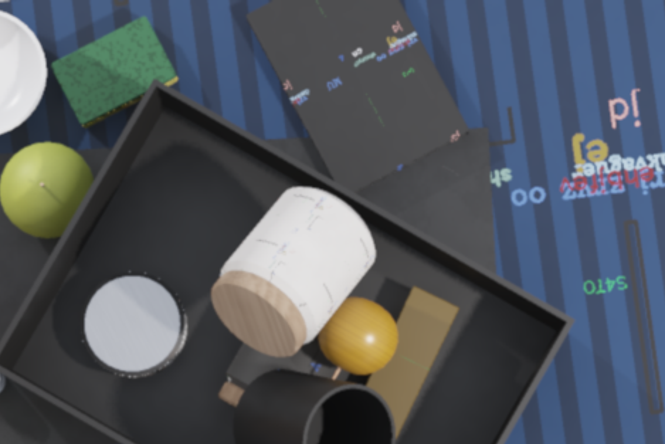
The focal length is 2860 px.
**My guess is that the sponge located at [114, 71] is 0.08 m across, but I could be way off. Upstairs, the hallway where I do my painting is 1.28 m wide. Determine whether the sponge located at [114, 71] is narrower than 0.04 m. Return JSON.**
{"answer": false}

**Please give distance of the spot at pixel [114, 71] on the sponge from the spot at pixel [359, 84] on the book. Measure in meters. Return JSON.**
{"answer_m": 0.2}

